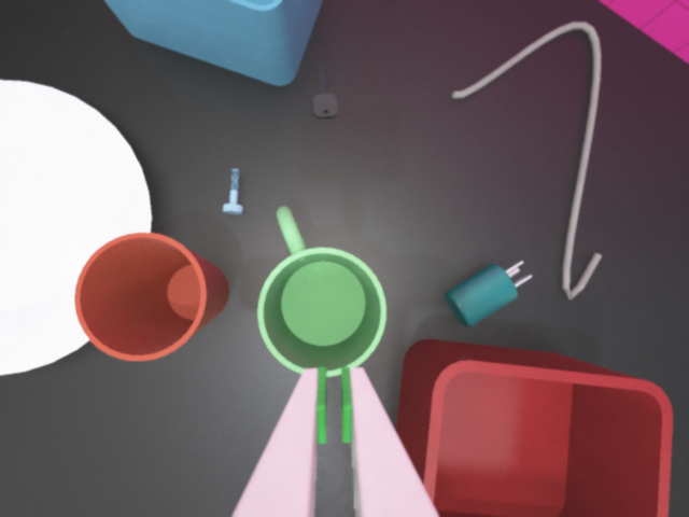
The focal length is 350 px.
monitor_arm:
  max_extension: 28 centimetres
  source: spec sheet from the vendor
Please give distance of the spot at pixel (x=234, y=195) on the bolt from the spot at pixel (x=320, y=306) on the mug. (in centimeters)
11.1
